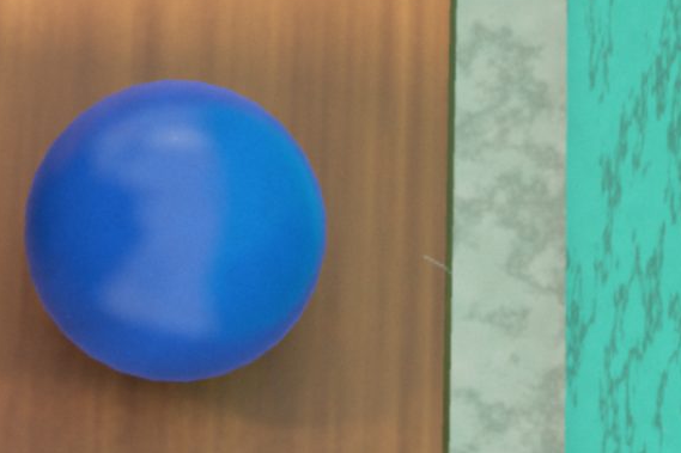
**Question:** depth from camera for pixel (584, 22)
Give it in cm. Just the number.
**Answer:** 143.8

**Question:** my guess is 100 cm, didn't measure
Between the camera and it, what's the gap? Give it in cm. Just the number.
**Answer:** 143.8

